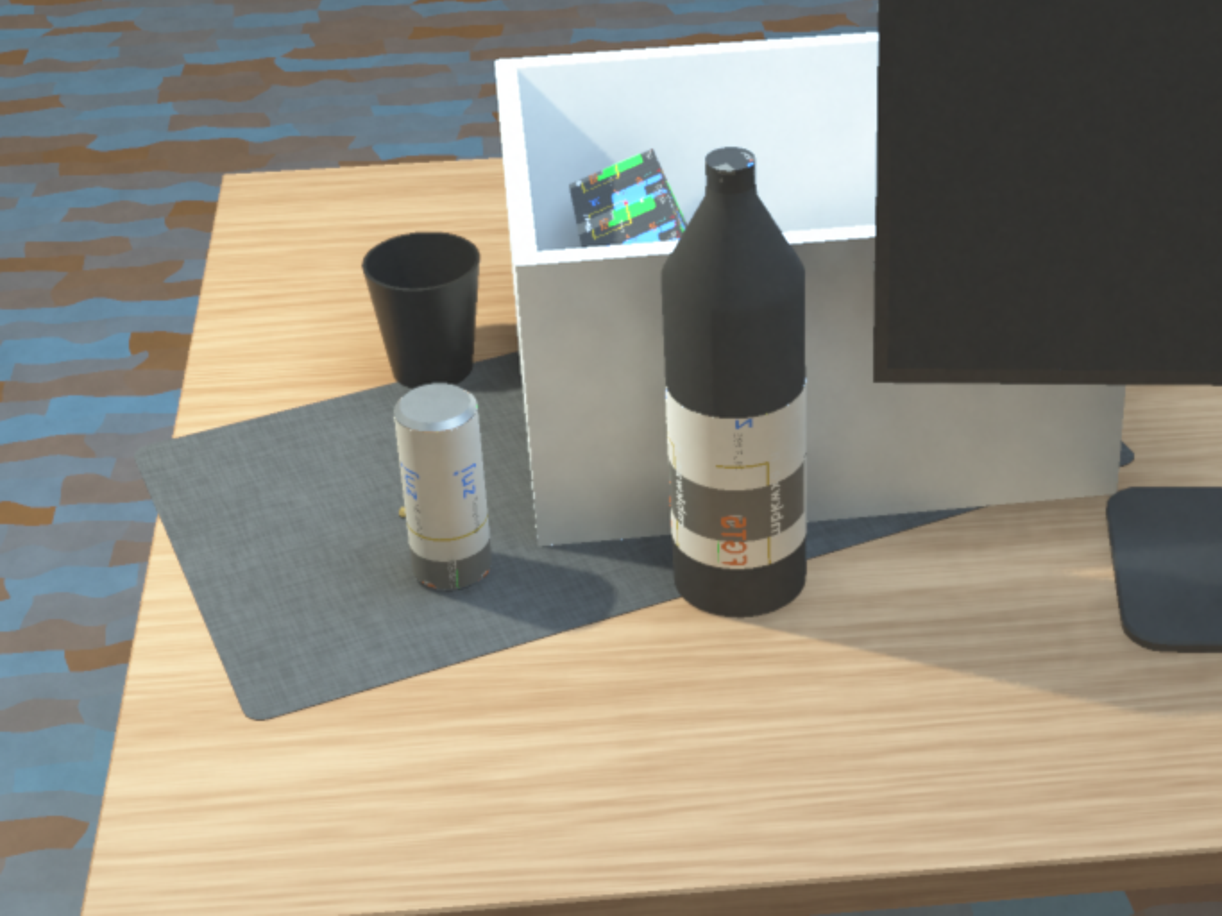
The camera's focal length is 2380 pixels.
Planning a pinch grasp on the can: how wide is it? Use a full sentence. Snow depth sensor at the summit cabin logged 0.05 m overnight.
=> The span of the can from edge to edge is 0.05 m.
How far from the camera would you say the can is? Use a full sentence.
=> The z-distance from the camera to the can is 1.52 m.
